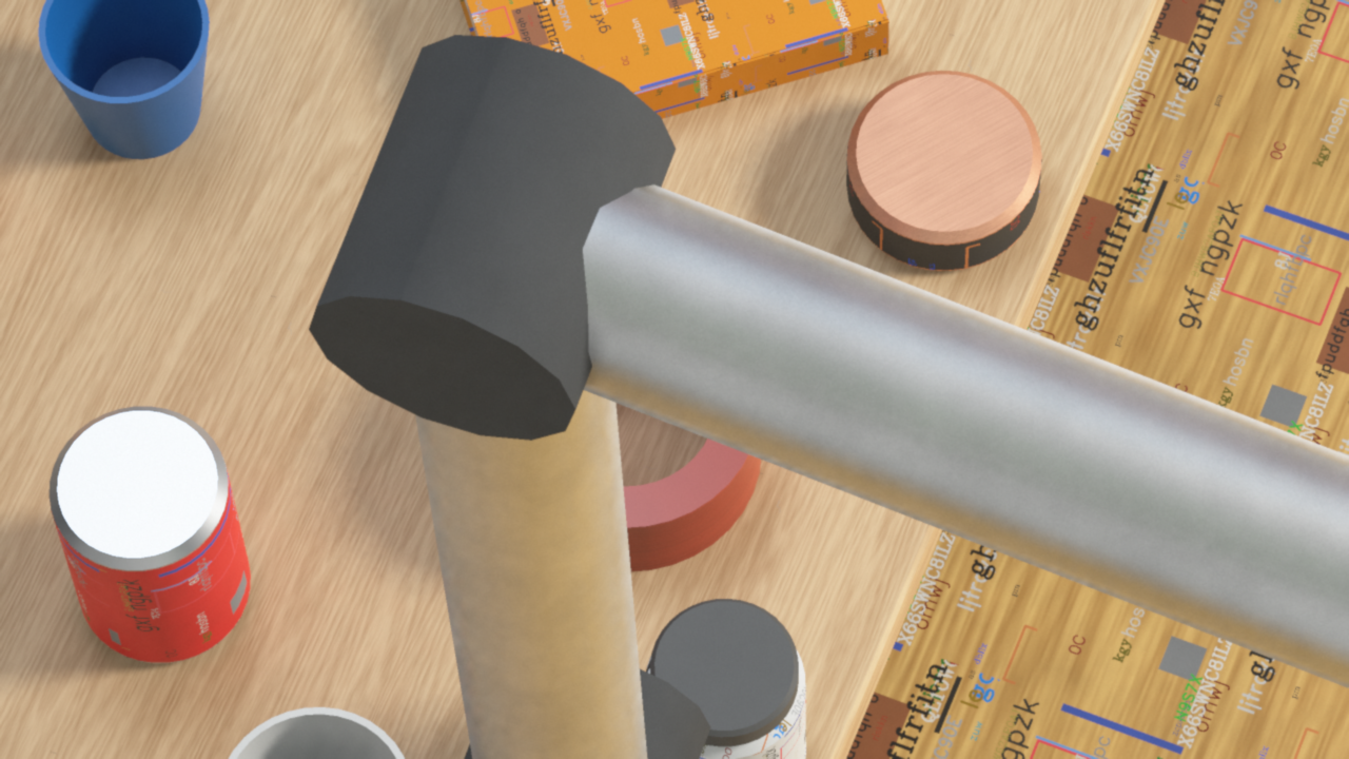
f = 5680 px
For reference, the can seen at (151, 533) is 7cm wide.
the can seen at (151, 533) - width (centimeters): 7
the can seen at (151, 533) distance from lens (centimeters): 223
